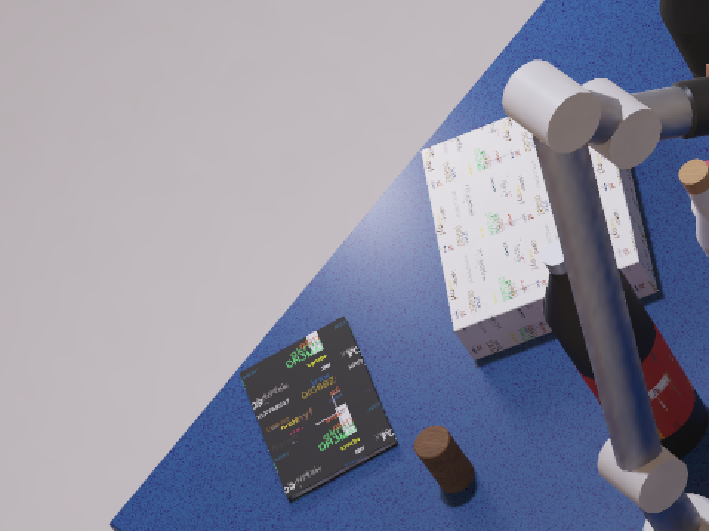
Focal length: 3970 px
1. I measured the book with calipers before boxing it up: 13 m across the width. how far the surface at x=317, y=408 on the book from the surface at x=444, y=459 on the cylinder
22 cm.
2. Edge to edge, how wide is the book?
That 13 m doesn't fit this picture. I'd estimate 13 cm.
